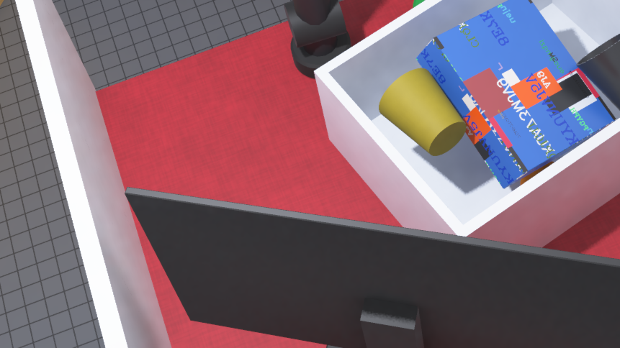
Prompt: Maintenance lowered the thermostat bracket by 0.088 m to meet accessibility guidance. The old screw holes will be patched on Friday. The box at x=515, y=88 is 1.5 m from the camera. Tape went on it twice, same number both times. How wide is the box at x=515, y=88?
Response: 0.17 m

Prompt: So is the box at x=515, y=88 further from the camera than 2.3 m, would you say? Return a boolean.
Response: false

